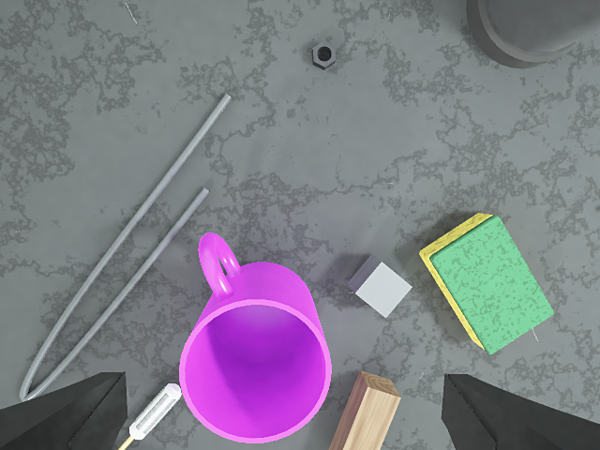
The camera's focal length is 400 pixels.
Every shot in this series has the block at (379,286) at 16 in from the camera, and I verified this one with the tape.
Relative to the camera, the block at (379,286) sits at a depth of 16 in.
